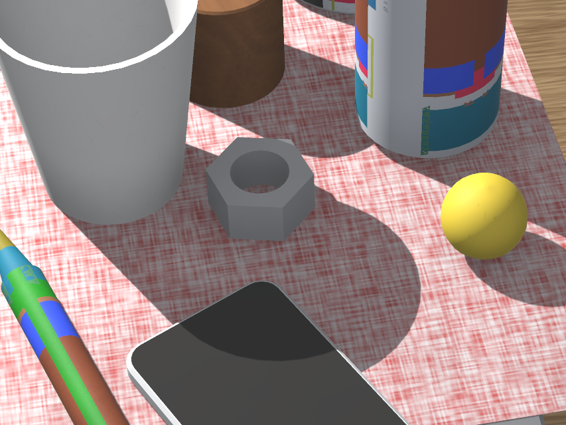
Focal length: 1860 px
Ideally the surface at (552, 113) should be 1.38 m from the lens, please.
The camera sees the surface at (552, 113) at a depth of 1.83 m.
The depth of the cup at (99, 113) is 0.71 m.
